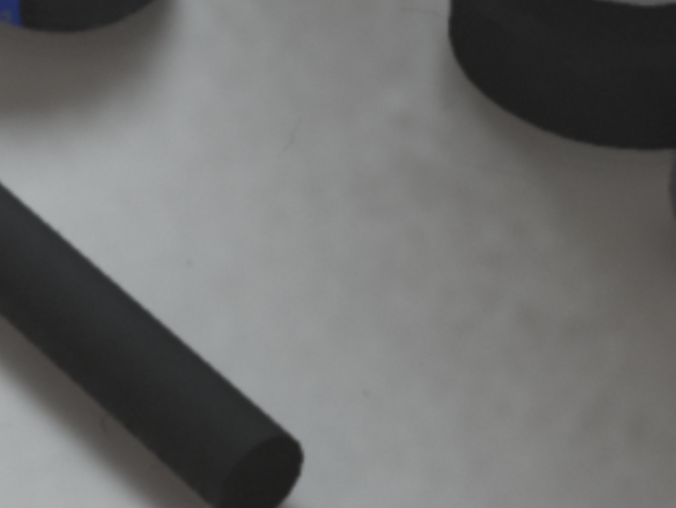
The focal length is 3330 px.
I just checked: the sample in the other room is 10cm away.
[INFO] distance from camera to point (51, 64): 92cm
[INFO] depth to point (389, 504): 79cm
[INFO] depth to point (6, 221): 83cm
